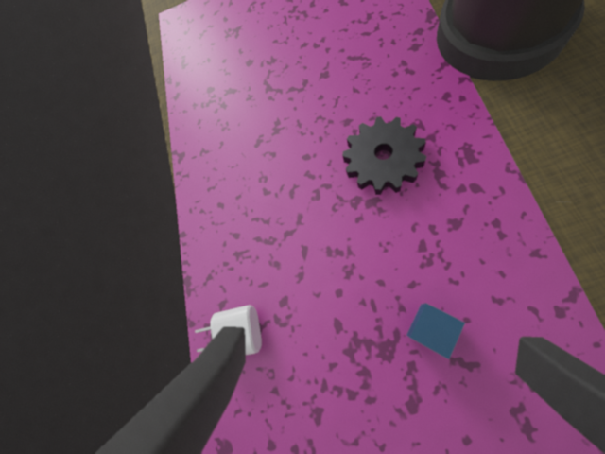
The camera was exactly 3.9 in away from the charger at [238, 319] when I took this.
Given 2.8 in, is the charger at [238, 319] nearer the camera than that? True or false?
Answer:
False
